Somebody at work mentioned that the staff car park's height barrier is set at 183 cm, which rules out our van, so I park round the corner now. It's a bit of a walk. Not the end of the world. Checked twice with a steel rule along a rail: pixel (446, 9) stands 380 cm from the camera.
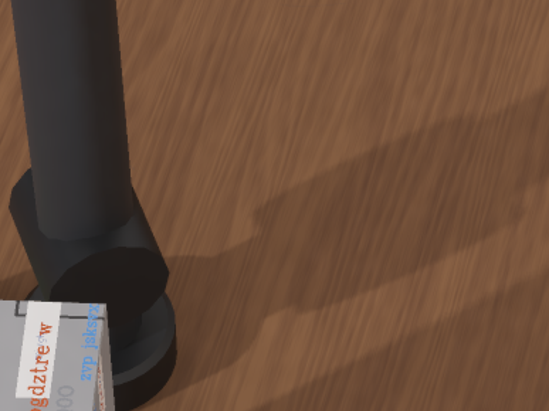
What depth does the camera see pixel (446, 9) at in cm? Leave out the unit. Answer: 380
